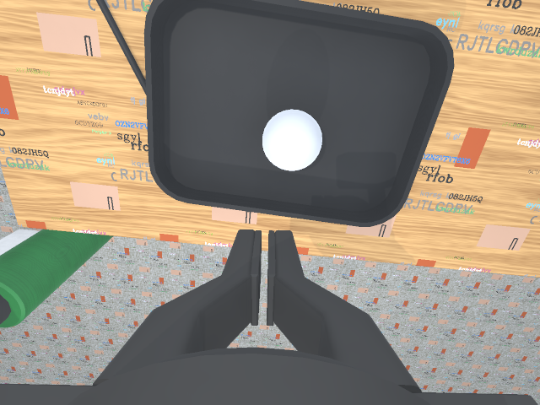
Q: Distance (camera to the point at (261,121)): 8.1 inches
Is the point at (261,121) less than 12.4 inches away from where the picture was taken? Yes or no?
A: Yes
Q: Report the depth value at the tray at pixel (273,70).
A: That's 7.5 inches.
